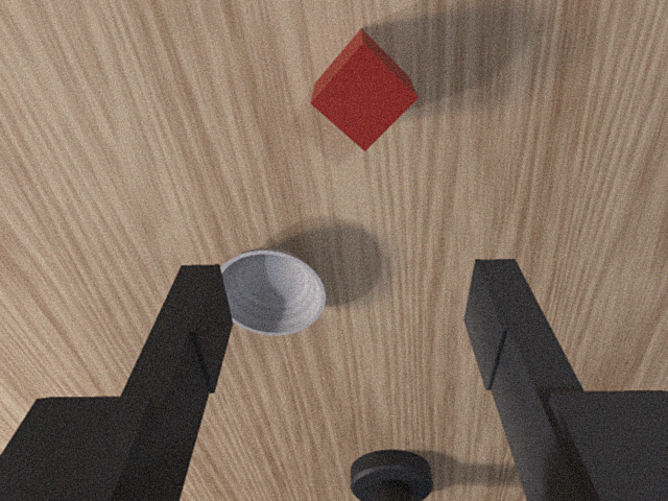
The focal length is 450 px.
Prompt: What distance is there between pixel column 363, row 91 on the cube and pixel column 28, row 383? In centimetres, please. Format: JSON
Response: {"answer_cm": 42.1}

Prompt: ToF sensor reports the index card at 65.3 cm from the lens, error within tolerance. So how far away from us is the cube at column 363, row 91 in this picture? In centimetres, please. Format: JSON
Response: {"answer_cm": 22.1}

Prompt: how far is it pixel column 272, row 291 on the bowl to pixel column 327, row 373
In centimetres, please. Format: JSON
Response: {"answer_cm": 10.7}

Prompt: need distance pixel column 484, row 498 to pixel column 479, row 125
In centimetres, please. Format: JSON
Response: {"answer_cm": 45.9}

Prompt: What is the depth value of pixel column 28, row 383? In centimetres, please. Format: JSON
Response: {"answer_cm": 42.6}

